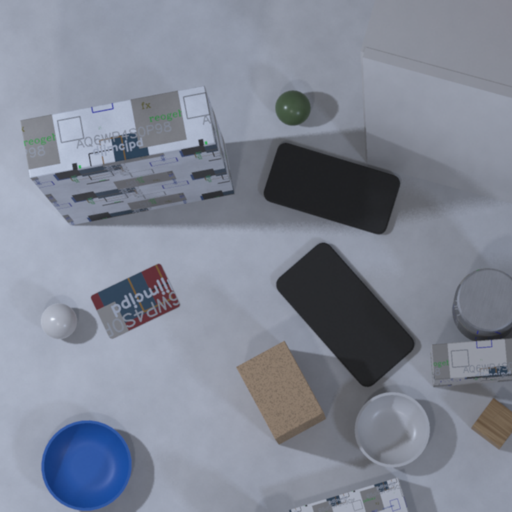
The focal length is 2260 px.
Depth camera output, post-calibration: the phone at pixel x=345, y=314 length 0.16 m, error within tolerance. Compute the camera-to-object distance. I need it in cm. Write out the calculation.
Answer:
Physical size: about 16.0 cm (as stated)
Endpoints: (298, 261), (391, 367)
Size in pixels = sqrt((391 - 298)^2 + (367 - 261)^2) = 141 px
Distance = focal length * physical size / size in pixels = 2260 * 16.0 / 141 = 256.5 cm
